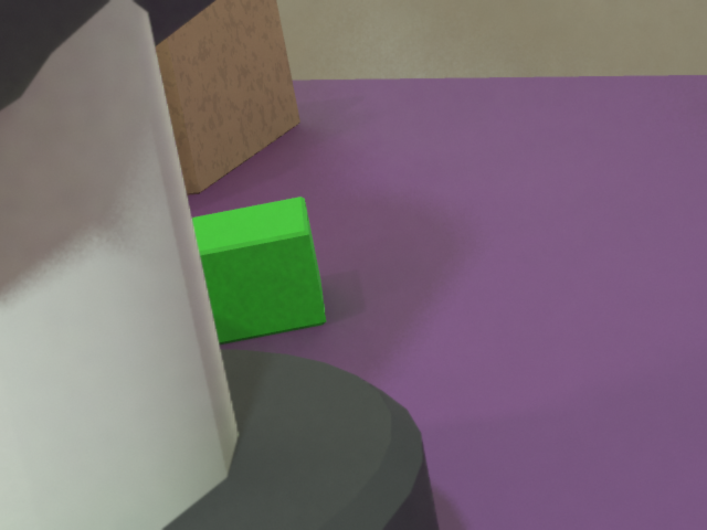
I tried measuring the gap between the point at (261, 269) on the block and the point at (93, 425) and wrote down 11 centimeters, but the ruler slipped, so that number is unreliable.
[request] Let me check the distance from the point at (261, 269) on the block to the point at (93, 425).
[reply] about 20.5 centimeters
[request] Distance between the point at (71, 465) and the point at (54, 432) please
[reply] about 0.5 centimeters
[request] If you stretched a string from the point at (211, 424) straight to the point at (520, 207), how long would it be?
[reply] about 27.7 centimeters
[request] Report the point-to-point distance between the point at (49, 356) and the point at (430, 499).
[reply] about 6.5 centimeters
